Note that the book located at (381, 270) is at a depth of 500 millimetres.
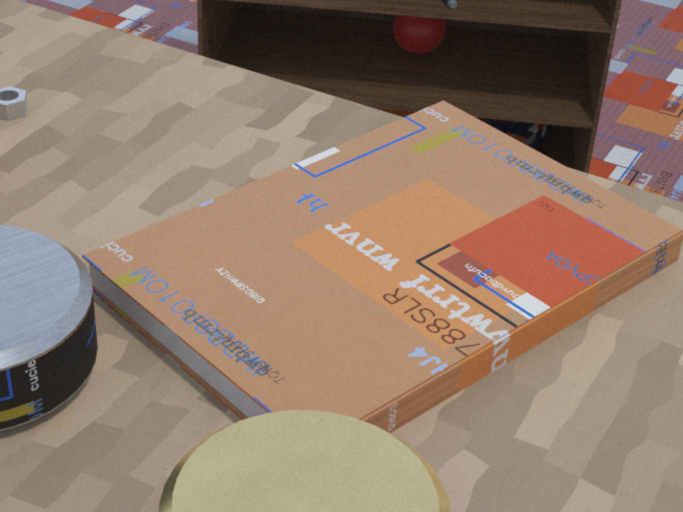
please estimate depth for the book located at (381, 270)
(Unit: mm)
500 millimetres
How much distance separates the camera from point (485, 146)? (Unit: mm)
580 millimetres
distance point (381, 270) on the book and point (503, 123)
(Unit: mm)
1426 millimetres
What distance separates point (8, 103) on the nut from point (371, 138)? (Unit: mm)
173 millimetres
